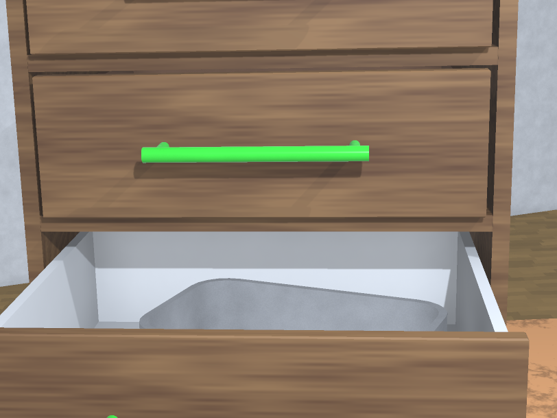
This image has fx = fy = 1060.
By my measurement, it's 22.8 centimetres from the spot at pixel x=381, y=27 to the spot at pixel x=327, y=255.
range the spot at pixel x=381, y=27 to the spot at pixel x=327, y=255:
22.8 centimetres
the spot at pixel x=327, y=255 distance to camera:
89.9 centimetres
